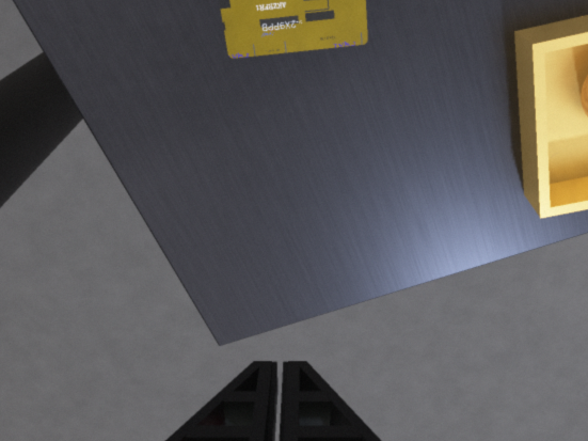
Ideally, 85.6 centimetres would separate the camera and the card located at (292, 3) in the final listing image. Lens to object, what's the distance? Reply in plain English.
The camera is separated from the card located at (292, 3) by 35.1 centimetres.

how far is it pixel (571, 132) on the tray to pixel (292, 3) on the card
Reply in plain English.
Going straight from pixel (571, 132) on the tray to pixel (292, 3) on the card covers 19.8 centimetres.

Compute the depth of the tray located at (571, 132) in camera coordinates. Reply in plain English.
Seen from the camera, the tray located at (571, 132) lies at a depth of 38.6 centimetres.

